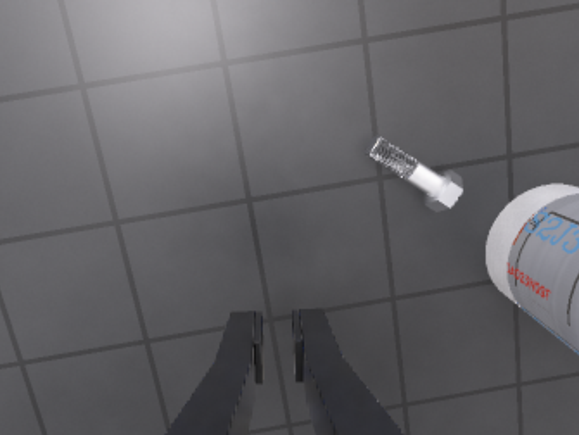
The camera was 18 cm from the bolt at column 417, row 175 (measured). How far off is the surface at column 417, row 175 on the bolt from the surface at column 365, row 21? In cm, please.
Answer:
6.2 cm
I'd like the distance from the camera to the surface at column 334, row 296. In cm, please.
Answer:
The depth is 20.4 cm.
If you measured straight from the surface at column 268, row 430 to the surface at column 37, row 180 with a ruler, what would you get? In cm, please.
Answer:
Straight line: 14.9 cm.
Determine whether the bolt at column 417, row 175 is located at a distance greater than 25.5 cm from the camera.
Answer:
no
